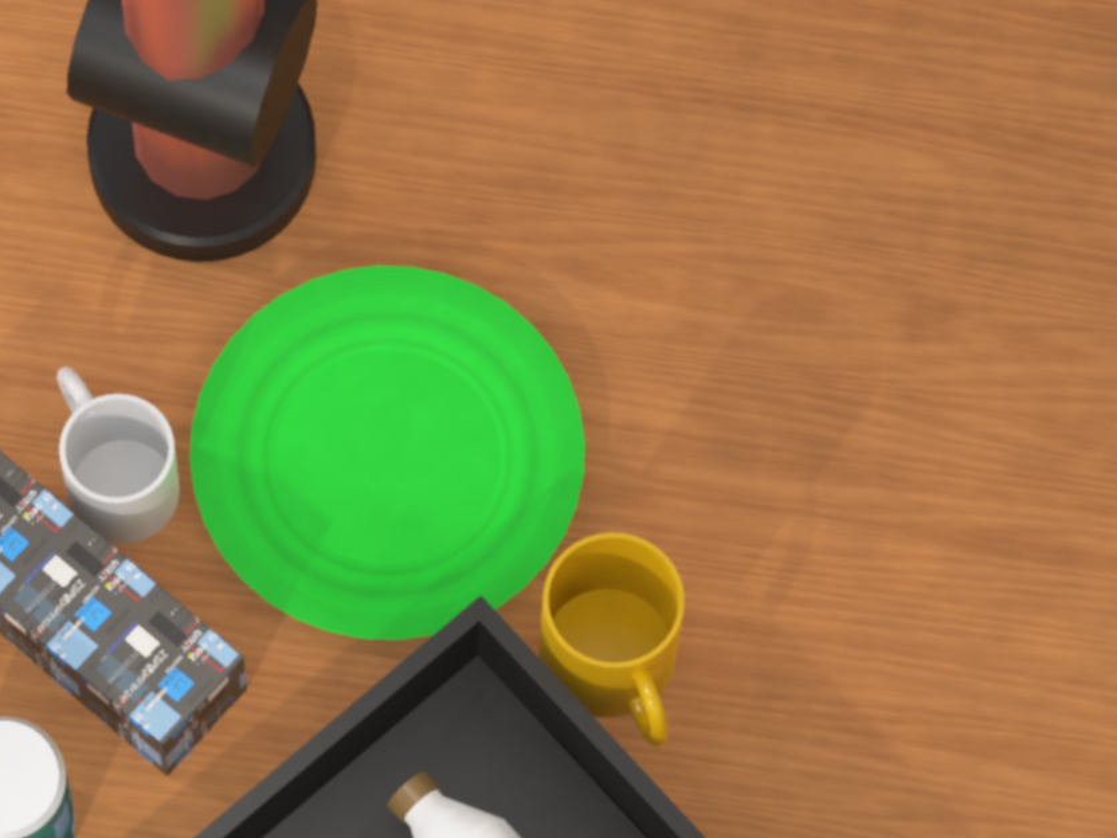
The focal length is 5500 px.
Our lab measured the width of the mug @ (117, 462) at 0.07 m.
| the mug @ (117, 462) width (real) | 0.07 m |
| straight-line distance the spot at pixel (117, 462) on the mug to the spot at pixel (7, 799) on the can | 0.27 m |
